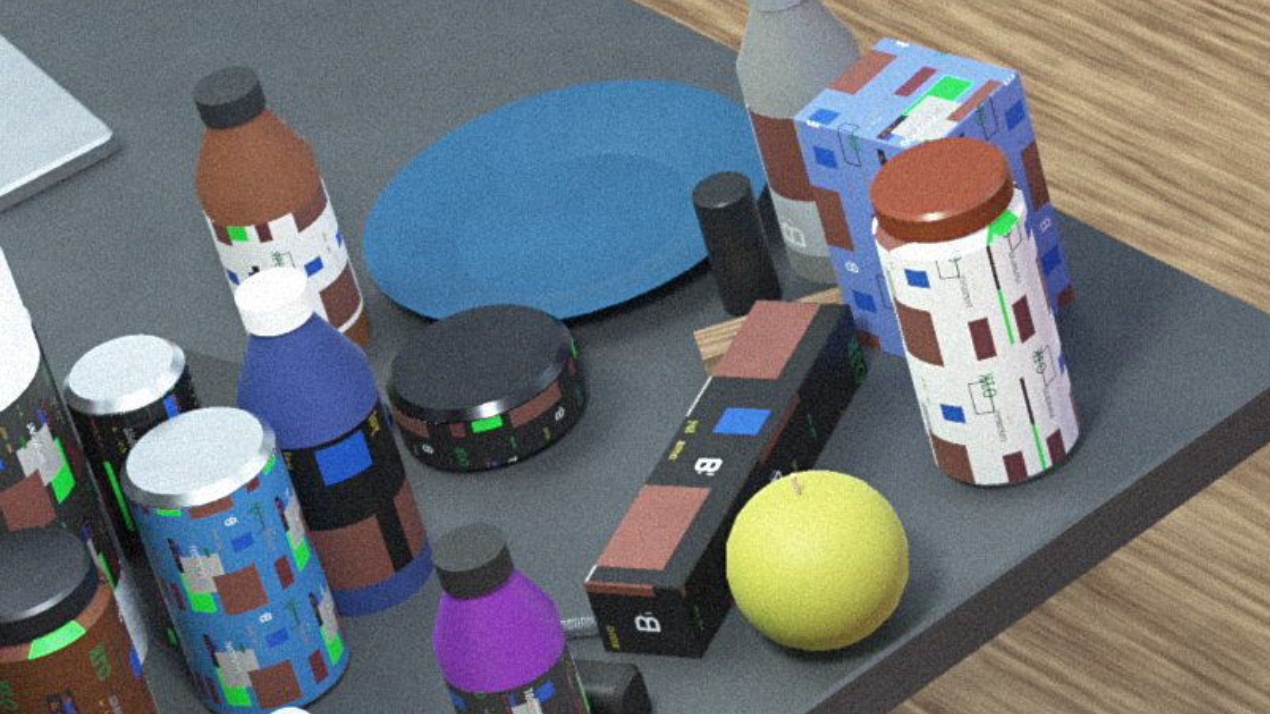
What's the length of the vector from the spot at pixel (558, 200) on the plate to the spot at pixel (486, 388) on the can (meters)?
0.19 meters

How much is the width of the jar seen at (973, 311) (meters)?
0.06 meters

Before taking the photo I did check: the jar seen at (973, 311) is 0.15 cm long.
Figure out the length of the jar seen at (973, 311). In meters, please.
That 0.15 cm doesn't fit this picture. I'd estimate 0.15 meters.

